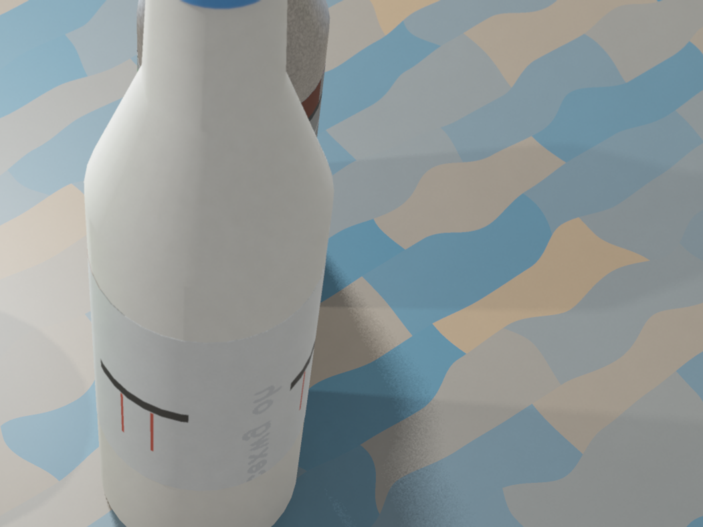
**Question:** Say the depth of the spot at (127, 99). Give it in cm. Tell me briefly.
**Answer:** About 38.3 cm.

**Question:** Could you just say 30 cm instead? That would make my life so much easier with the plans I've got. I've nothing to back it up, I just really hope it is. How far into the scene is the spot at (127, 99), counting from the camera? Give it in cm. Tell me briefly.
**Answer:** 38.3 cm or so.

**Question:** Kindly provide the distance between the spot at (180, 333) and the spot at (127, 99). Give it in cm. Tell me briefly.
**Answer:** I'd say 6 cm.

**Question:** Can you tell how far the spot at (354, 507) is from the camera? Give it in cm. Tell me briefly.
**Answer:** I'd say 51.7 cm.

